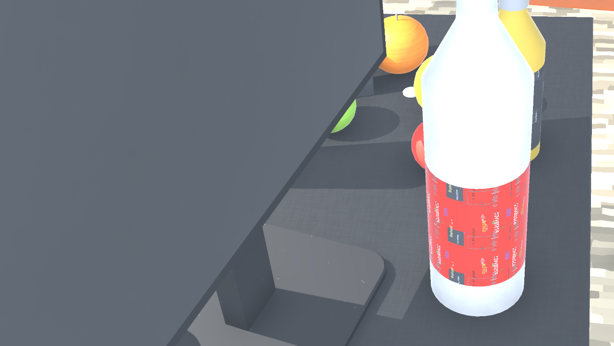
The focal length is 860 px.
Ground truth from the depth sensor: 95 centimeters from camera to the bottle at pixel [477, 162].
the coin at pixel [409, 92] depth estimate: 151 centimeters
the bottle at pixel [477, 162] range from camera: 95 centimeters
